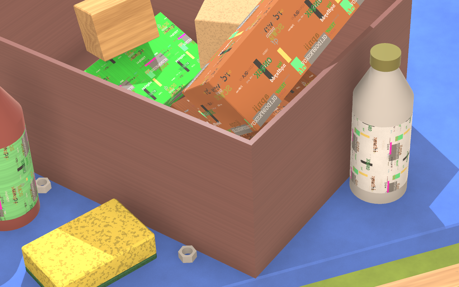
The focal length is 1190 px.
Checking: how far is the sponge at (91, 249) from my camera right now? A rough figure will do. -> ~116 cm.
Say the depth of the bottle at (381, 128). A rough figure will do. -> ~118 cm.
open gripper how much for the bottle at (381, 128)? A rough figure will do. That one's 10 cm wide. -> 10 cm.
